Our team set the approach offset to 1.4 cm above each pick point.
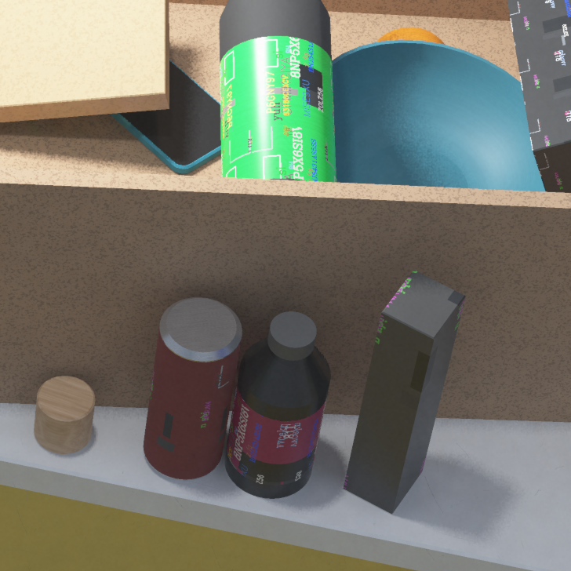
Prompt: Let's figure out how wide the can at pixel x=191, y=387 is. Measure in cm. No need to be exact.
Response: 5

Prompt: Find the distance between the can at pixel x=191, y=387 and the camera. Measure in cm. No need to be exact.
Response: 202

